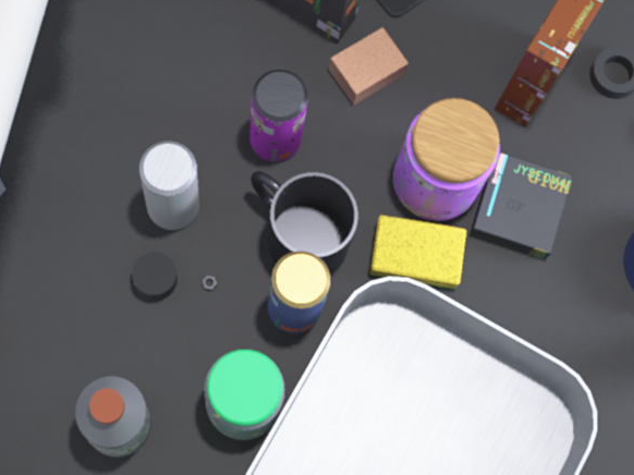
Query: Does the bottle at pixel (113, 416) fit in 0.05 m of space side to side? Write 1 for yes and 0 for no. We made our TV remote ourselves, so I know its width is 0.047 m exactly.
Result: 0
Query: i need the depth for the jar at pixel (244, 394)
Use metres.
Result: 1.24 m
